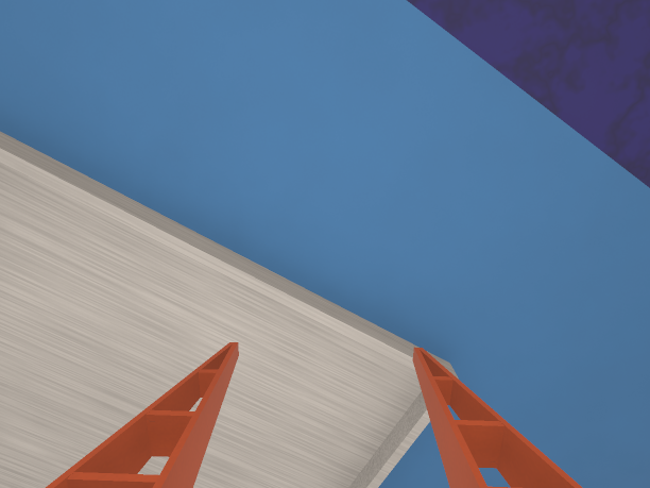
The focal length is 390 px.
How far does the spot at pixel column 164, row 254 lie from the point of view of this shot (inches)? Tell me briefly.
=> Close to 7.4 inches.
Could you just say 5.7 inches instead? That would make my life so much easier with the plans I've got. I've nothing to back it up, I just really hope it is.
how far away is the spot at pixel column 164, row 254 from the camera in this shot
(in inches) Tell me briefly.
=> Roughly 7.4 inches from the viewpoint.
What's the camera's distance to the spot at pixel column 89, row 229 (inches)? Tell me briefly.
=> Looks like 7.2 inches.
